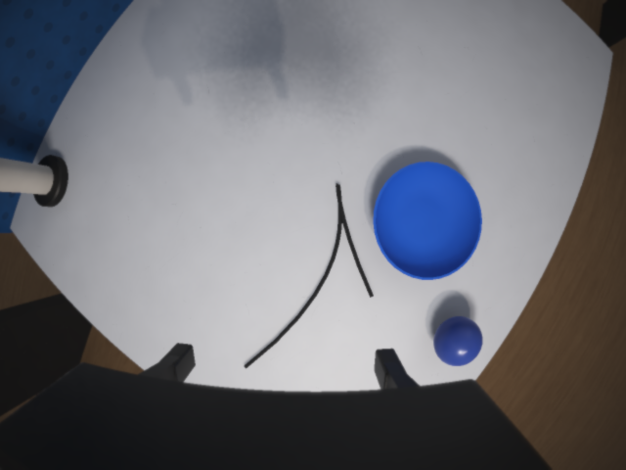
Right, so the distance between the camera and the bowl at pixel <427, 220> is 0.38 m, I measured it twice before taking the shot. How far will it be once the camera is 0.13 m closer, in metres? 0.25 m
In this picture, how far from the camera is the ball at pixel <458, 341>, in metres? 0.327 m
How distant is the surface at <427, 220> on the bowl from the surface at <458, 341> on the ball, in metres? 0.157 m
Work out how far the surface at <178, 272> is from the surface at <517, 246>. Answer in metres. 0.485 m
